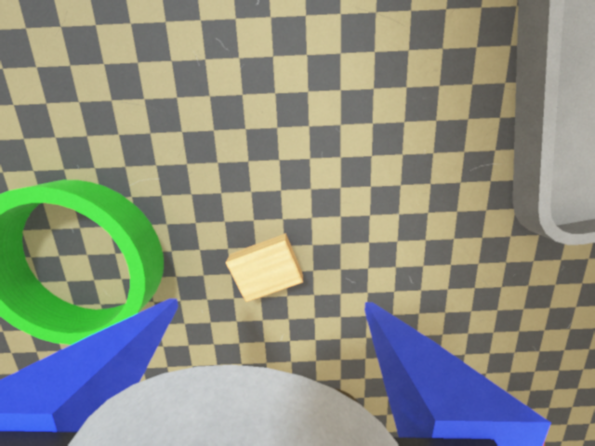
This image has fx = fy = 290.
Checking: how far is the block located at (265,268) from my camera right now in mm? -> 166 millimeters.
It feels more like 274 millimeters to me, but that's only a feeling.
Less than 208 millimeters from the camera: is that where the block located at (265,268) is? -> Yes.
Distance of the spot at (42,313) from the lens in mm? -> 172 millimeters.
